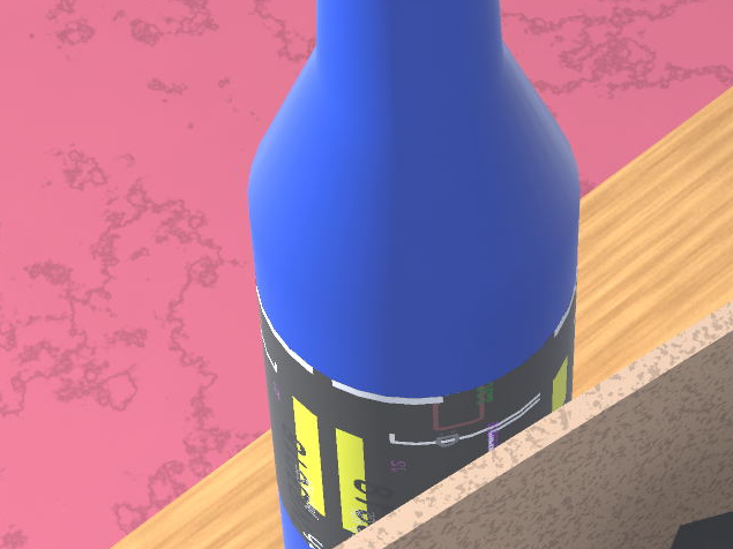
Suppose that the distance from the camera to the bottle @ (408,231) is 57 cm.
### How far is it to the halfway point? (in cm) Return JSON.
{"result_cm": 28.5}

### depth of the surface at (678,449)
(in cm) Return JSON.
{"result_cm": 56.6}

